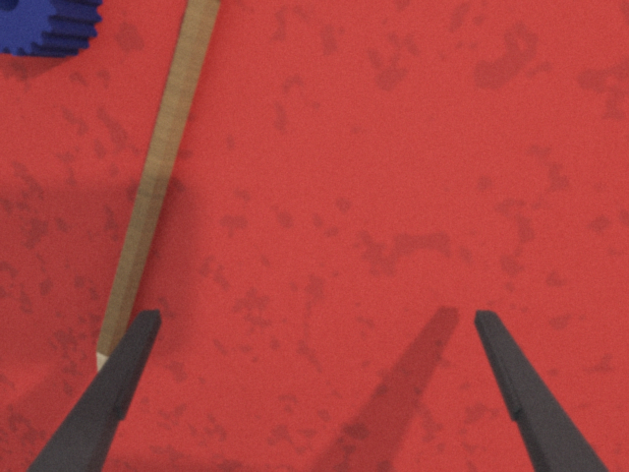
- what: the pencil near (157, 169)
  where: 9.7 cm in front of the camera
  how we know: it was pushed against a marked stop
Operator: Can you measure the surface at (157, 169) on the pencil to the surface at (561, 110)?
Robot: 7.4 cm
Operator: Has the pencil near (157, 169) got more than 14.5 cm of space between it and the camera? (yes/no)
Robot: No
